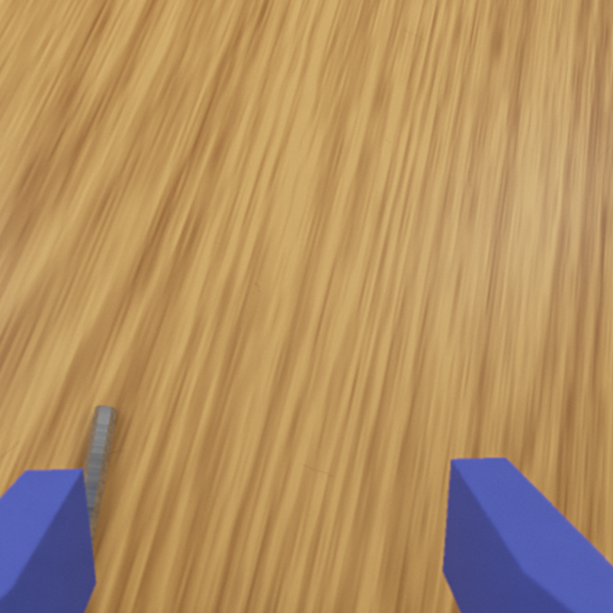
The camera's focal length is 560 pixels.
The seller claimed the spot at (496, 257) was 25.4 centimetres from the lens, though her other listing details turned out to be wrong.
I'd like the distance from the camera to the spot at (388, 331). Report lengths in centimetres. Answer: 17.8
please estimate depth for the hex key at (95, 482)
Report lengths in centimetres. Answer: 13.7
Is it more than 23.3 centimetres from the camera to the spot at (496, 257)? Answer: nope
